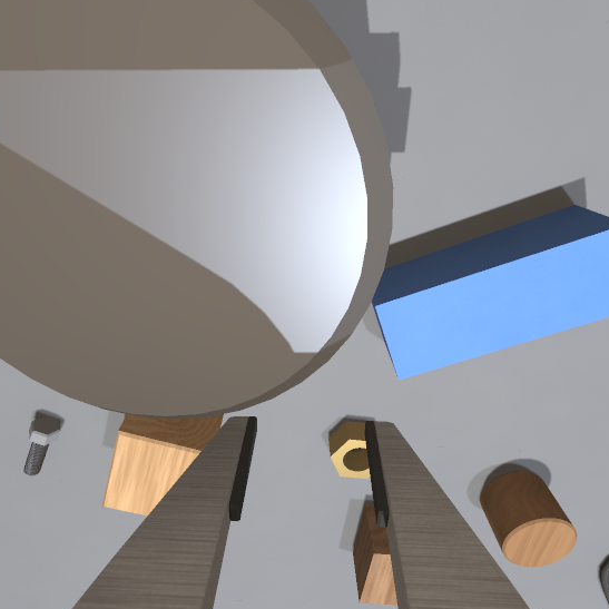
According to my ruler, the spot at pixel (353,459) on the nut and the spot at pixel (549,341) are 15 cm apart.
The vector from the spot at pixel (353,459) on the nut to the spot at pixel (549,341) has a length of 15 cm.
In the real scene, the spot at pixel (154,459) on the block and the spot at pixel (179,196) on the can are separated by 21.6 cm, point to point.
